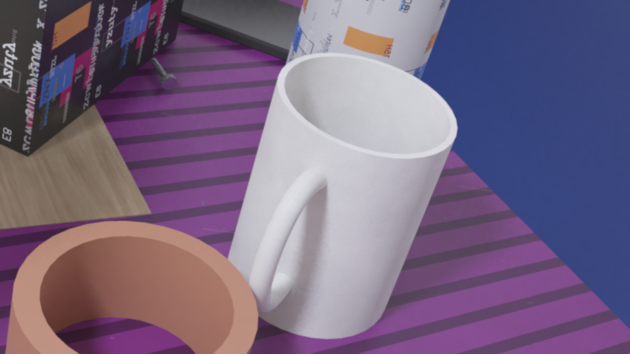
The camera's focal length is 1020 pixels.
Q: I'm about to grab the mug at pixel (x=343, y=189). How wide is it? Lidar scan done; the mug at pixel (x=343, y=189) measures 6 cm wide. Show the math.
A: Real span ≈ 6.0 cm, as given
So the width is 6.0 cm.
